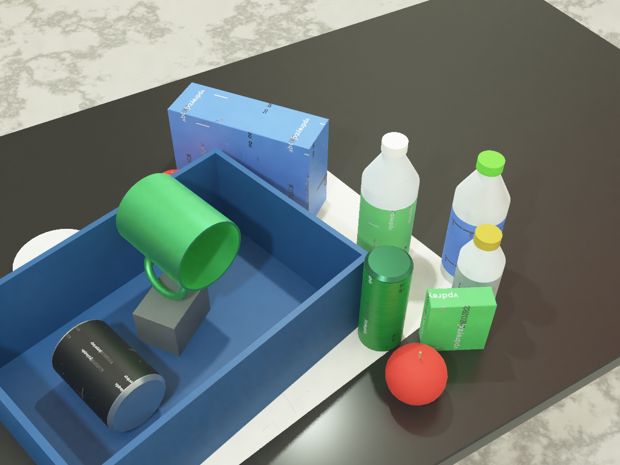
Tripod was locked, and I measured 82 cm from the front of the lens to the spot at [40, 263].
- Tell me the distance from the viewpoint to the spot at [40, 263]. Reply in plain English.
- It's 82 cm, as stated.
